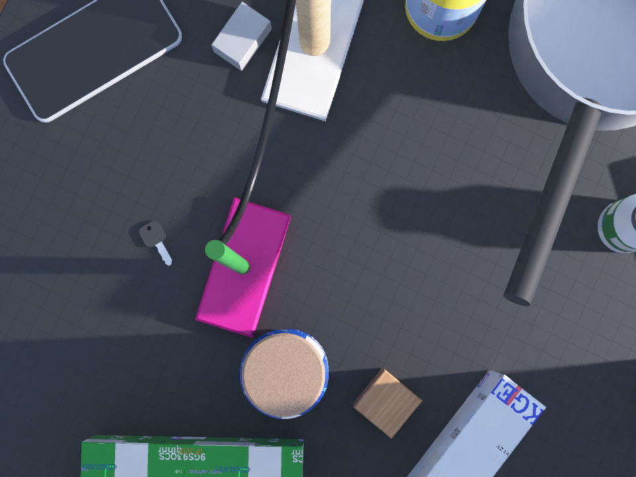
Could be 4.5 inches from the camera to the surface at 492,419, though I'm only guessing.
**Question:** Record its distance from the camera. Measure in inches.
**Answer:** Maybe 36.2 inches.

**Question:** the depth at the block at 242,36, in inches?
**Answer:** Maybe 39.4 inches.

